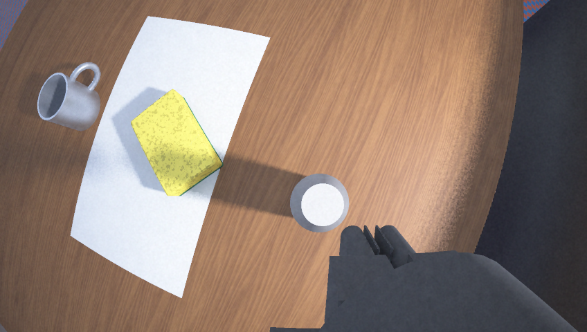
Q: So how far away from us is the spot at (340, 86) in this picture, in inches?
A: ~13.9 inches.
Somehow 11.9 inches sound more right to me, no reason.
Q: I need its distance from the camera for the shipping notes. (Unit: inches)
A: ~13.9 inches.
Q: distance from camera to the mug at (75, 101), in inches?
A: ~12.3 inches.
